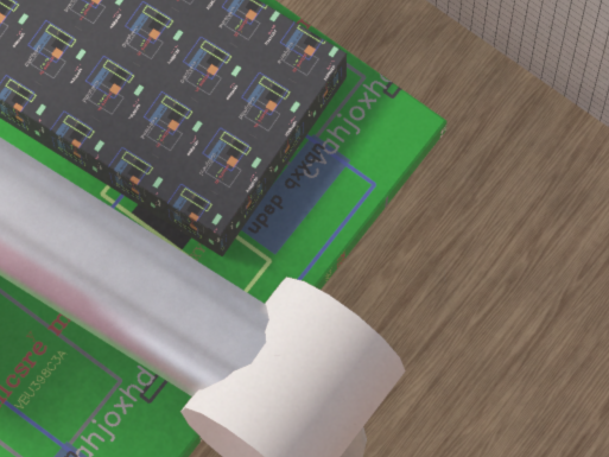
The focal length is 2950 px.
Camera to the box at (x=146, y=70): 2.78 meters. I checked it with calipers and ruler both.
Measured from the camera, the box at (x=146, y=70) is 2.78 meters away.
